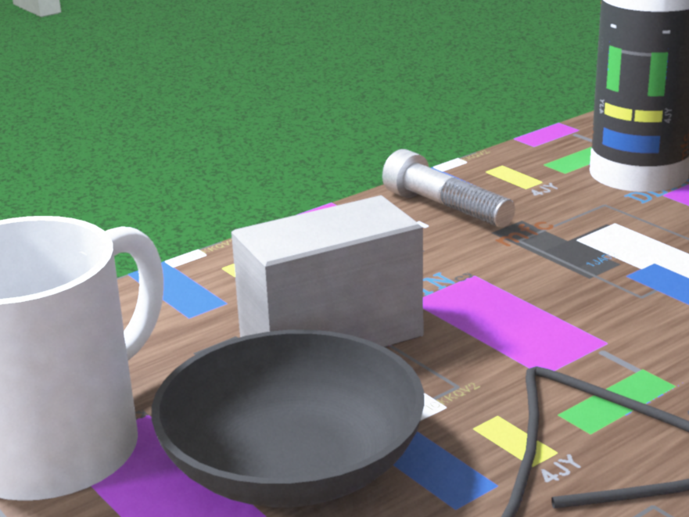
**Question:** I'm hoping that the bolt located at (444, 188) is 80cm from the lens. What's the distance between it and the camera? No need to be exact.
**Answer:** 64cm

